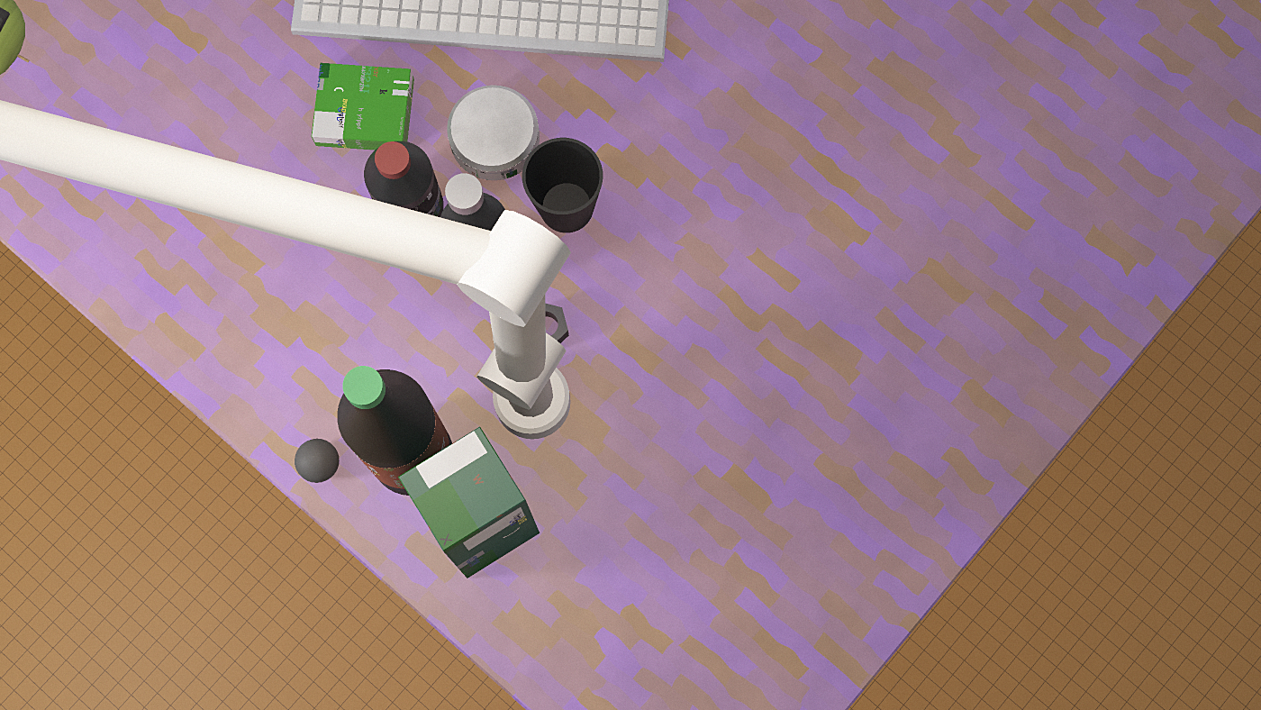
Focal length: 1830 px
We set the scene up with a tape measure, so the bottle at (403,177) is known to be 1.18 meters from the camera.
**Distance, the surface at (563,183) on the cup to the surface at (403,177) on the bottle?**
0.13 meters

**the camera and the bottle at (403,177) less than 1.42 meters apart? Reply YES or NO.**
YES

